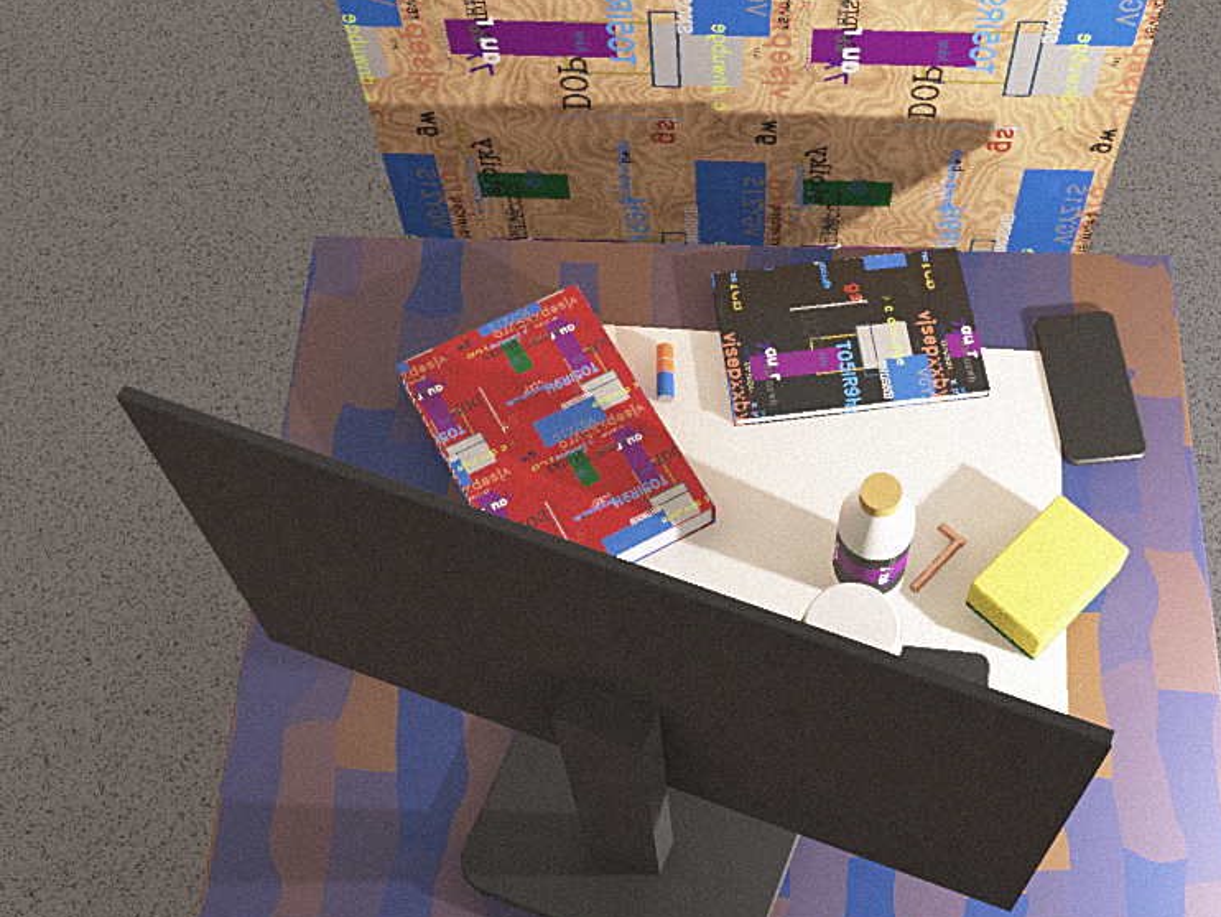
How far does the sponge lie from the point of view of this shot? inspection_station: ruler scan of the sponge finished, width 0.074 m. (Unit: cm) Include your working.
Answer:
Real size = 7.4 cm (your figure)
Edge pixels: (1010, 542), (1081, 610)
Apparent size = sqrt((1081 - 1010)^2 + (610 - 542)^2) = 98 px
Focal length ≈ 1670 px
Distance = focal length * real size / apparent size = 1670 * 7.4 / 98 = 126.1 cm
